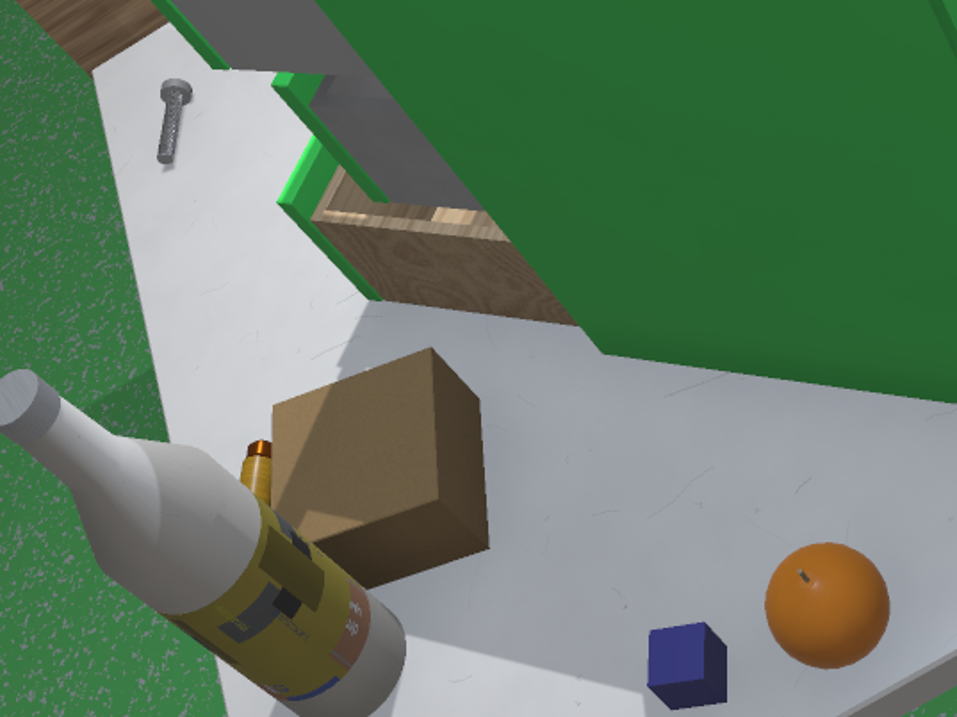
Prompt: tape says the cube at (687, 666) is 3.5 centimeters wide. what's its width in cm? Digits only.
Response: 3.5

